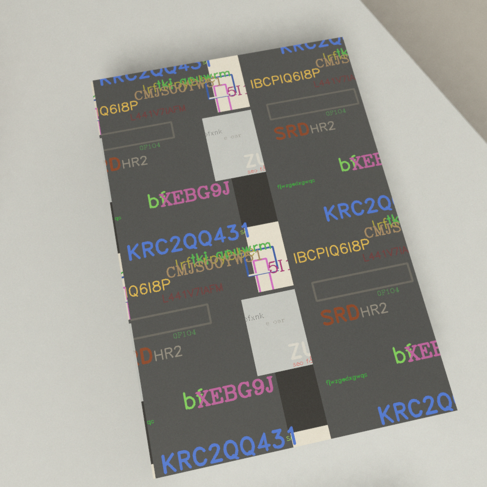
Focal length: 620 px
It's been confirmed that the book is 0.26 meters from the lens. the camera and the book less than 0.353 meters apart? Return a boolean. true
